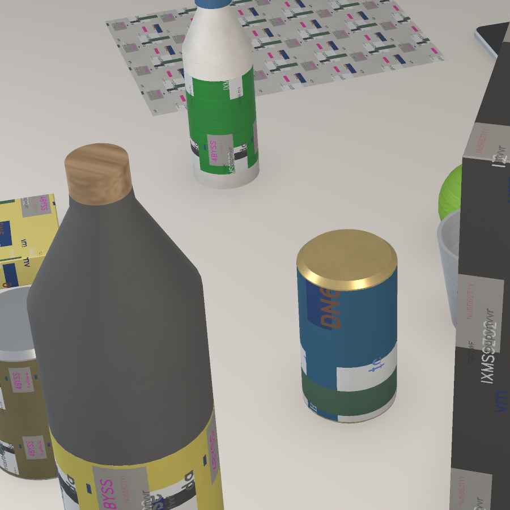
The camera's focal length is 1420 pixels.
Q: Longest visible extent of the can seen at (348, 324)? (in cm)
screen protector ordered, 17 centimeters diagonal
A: 13.3
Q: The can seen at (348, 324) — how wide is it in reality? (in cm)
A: 6.5
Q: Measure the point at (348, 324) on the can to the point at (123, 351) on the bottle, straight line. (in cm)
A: 26.1
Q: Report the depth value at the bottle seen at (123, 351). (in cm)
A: 68.1
